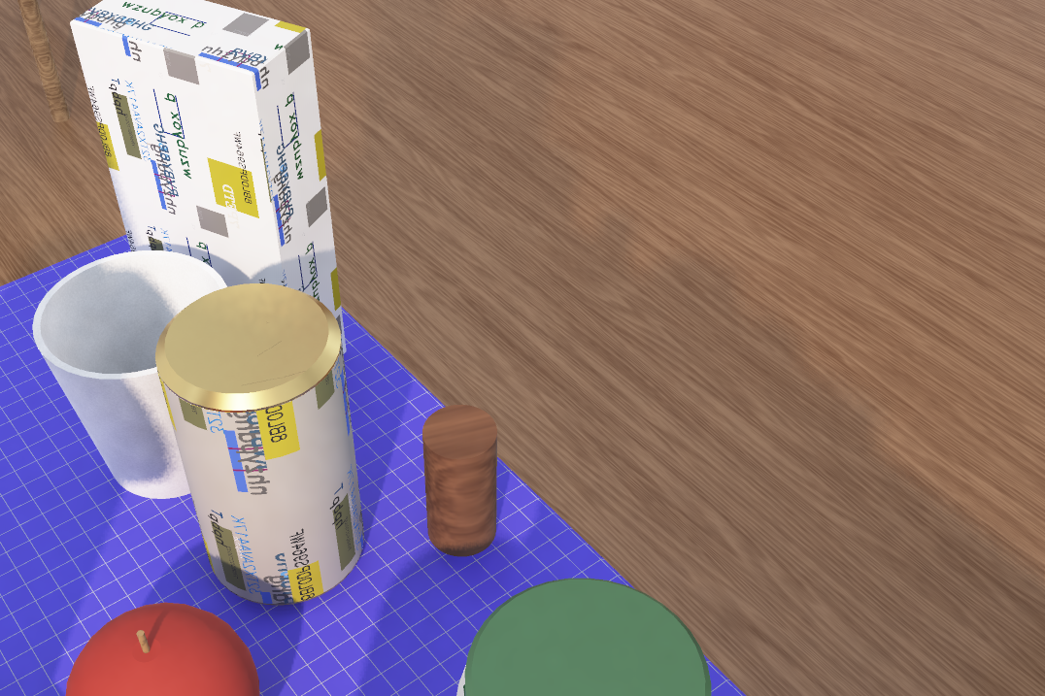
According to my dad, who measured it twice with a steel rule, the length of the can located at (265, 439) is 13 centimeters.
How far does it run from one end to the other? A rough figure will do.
That's given as 13 centimeters.
